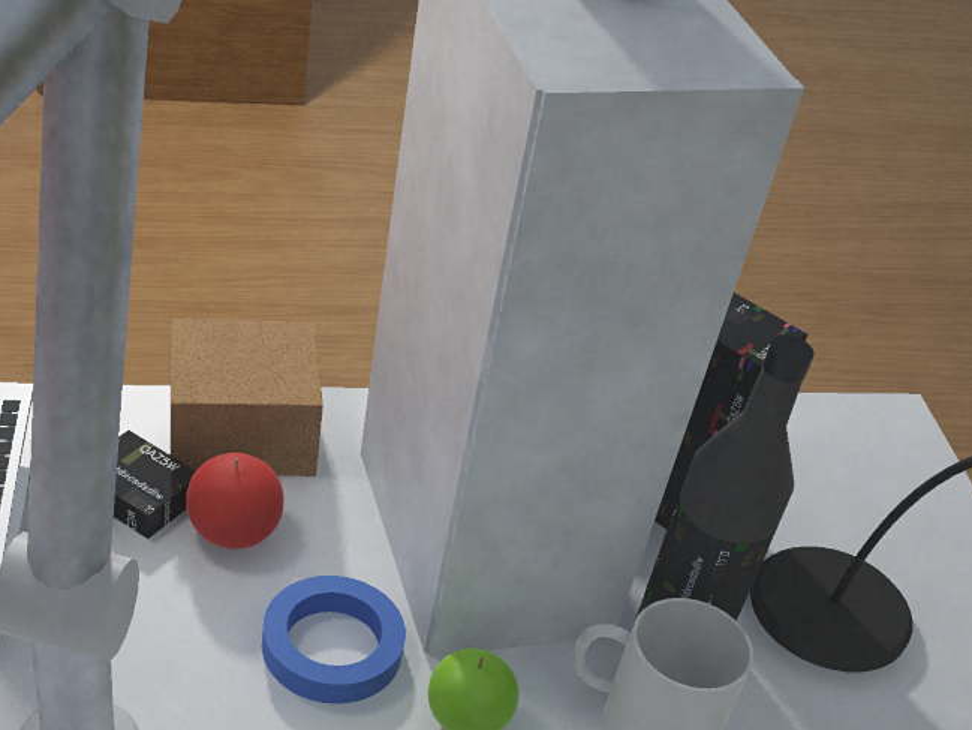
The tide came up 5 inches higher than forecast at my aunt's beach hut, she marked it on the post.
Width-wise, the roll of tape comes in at 4 inches.
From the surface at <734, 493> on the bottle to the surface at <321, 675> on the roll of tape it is 13 inches.
